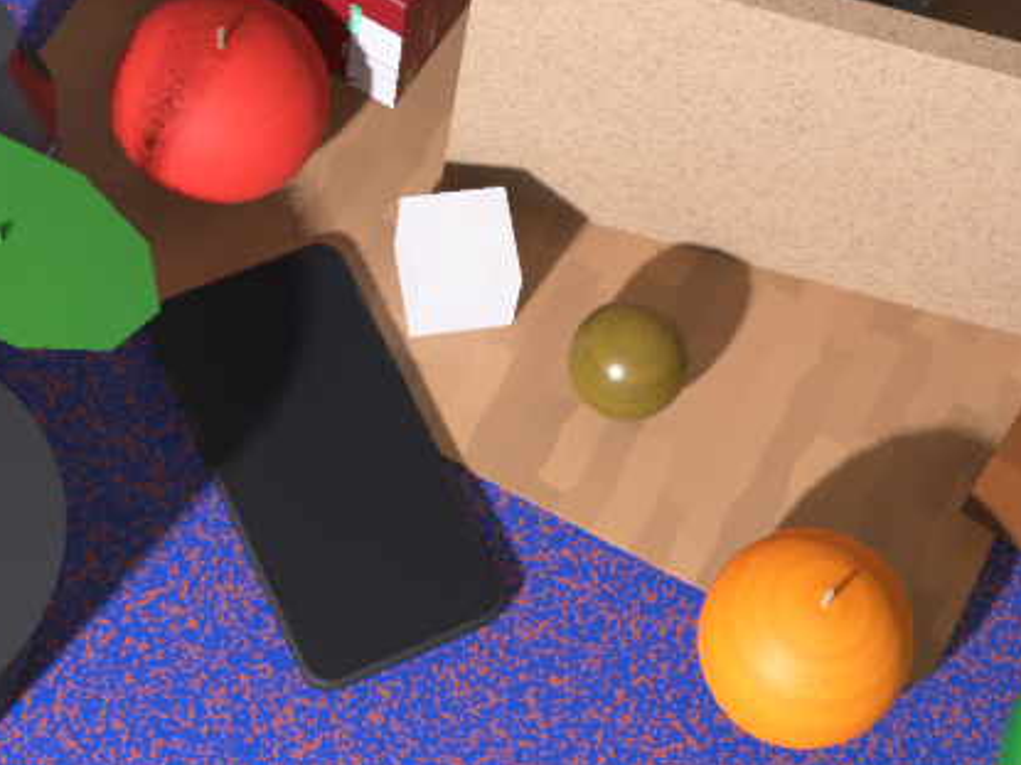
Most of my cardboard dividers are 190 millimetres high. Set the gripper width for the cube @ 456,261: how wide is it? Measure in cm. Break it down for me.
Distance: about 100.3 cm
Edge pixels: (399, 268), (514, 254)
Apparent size = sqrt((514 - 399)^2 + (268 - 254)^2) = 116 px
Focal length: about 2880 px
Physical size = distance * apparent size / focal length = 100.3 * 116 / 2880 = 4.0 cm
